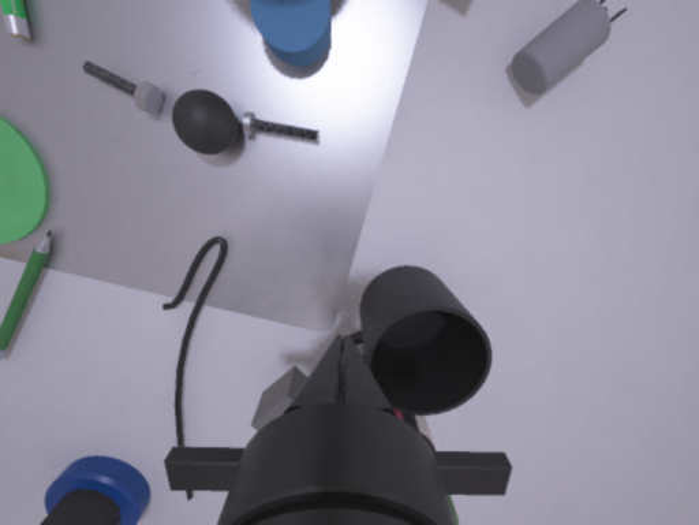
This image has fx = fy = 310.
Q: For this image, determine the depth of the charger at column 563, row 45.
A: 19.2 cm
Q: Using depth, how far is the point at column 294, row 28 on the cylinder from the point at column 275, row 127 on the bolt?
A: 5.9 cm
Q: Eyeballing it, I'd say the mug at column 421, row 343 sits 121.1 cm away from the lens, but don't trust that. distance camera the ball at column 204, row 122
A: 19.2 cm
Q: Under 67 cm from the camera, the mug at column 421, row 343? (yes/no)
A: Yes
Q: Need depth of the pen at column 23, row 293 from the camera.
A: 25.2 cm
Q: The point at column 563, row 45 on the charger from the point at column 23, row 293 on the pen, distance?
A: 42.7 cm
